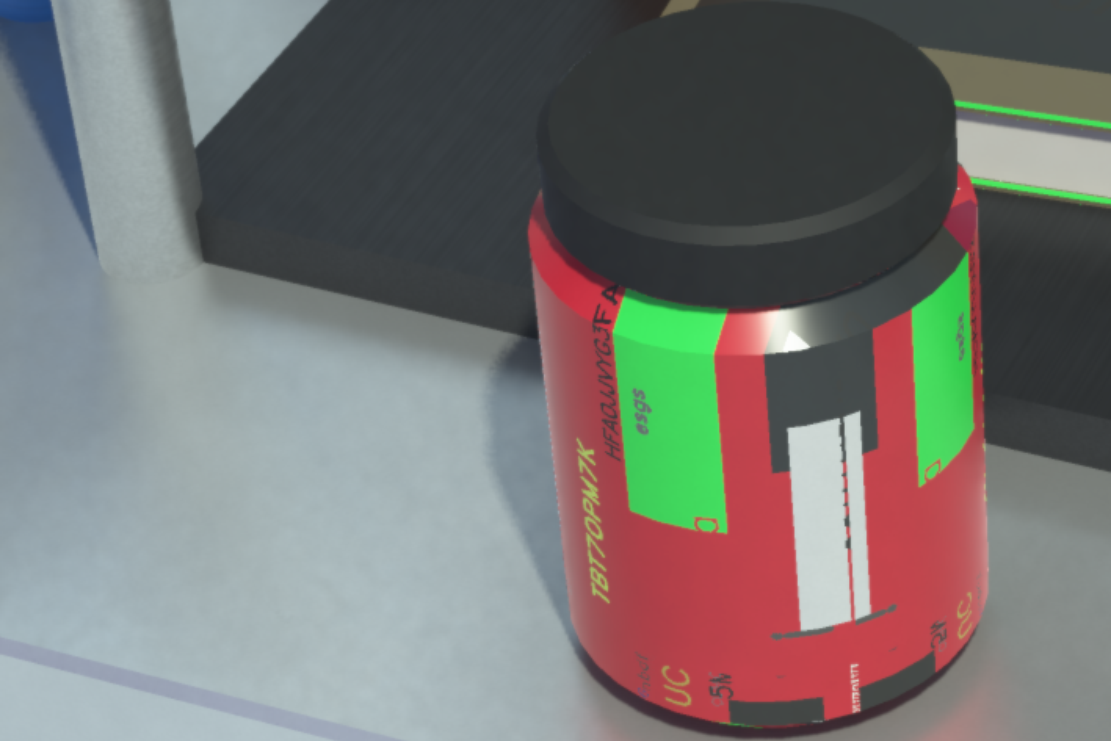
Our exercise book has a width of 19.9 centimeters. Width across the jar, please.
6.8 centimeters
